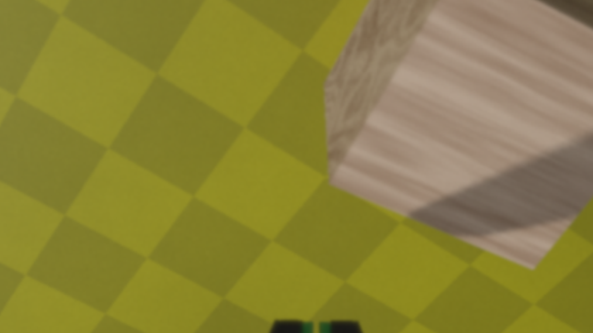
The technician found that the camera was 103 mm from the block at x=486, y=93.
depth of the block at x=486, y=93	103 mm
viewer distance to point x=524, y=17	97 mm
